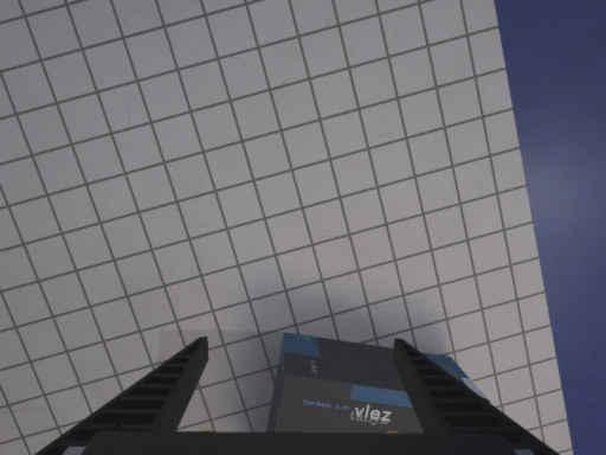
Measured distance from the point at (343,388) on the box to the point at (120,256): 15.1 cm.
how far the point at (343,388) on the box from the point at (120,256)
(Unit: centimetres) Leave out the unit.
15.1
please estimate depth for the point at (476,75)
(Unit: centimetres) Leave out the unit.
22.6
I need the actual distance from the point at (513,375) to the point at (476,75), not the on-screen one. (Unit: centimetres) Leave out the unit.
19.4
